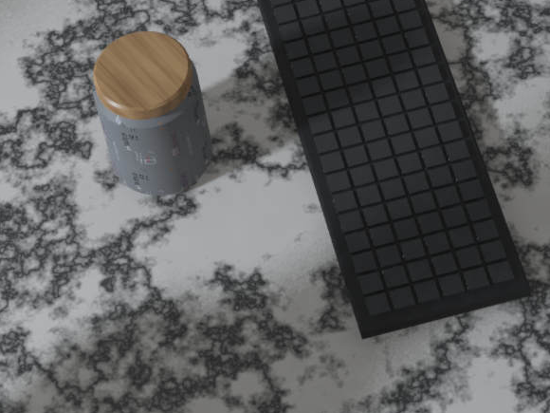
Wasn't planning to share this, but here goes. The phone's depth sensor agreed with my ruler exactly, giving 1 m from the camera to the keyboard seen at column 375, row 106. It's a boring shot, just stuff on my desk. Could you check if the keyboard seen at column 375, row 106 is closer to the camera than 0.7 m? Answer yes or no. No.
